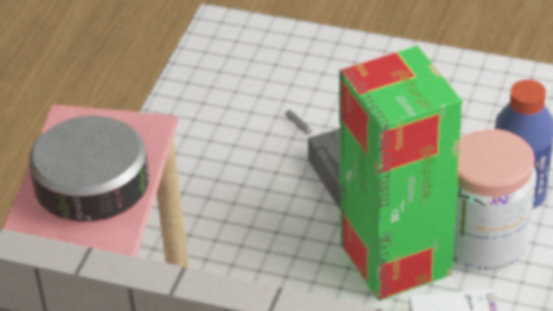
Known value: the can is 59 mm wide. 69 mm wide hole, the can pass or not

Yes.

